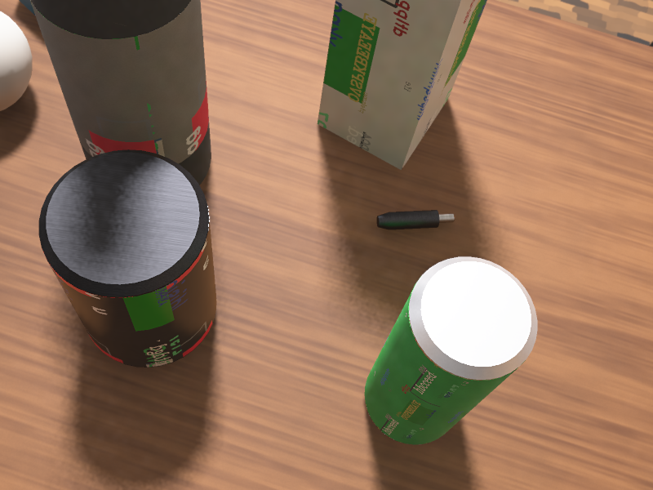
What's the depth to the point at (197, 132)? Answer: I'd say 41.9 cm.
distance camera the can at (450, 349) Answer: 29.2 cm.
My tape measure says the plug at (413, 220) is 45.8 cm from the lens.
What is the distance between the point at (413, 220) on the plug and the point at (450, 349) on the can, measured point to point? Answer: 17.5 cm
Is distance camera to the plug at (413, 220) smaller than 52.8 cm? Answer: yes
